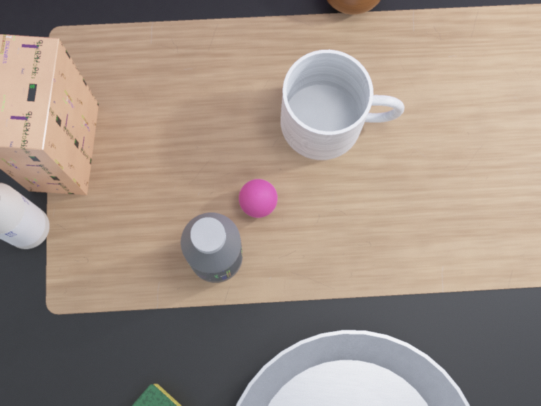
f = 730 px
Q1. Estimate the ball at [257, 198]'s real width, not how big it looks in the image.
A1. Roughly 38mm.

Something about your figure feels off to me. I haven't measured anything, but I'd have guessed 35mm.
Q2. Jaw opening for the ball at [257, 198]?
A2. Roughly 38mm.

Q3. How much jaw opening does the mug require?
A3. Roughly 107mm.

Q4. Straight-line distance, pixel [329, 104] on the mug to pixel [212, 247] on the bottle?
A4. Roughly 241mm.

